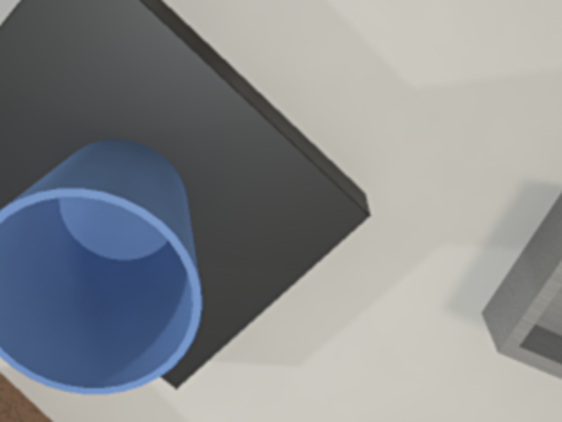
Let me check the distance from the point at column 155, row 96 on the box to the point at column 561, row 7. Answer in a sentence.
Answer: It's about 0.179 meters.
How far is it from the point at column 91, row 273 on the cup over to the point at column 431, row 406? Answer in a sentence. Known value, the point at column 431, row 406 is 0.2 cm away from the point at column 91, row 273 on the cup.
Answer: 0.2 cm can't be right. It looks like about 0.204 meters.
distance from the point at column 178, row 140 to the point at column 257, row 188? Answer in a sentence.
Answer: It comes to 0.041 meters.
